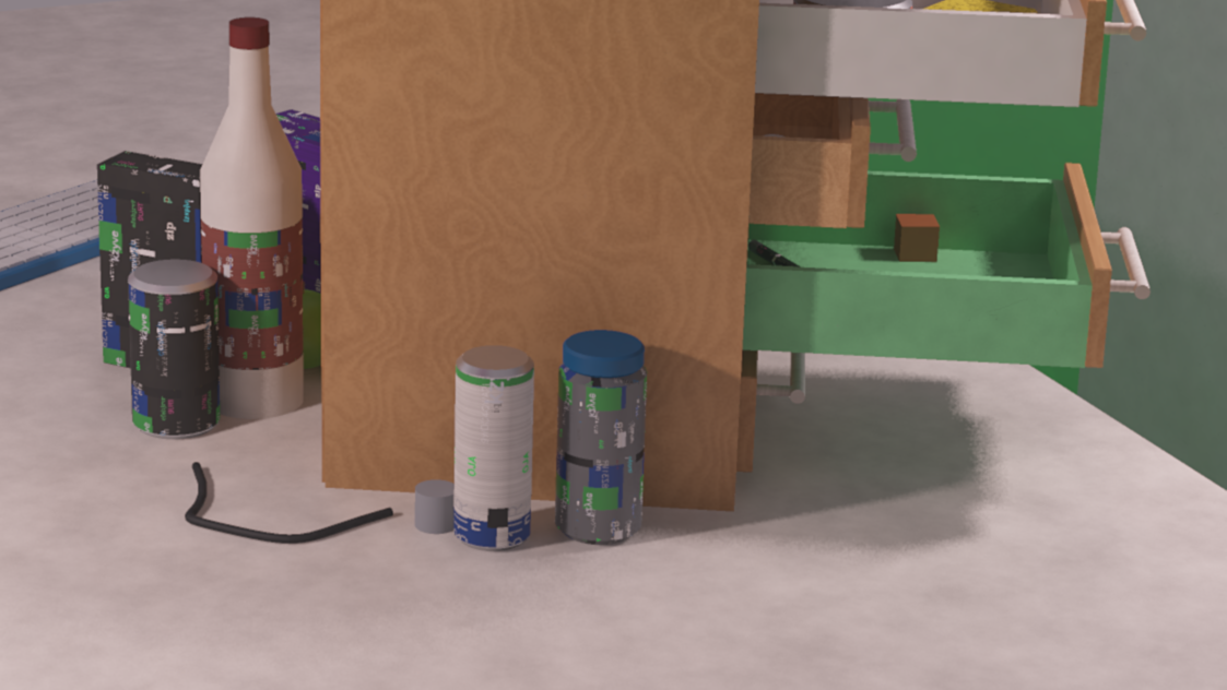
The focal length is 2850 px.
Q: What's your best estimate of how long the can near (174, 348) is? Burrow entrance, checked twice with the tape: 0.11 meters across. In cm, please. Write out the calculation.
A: Depth ≈ 211.9 cm
Edges: (172, 260), (177, 437)
Size in the image = √((177 − 172)² + (437 − 260)²) = 177 px
Actual size = depth × size in the image / focal length = 211.9 × 177 / 2850 = 13.2 cm
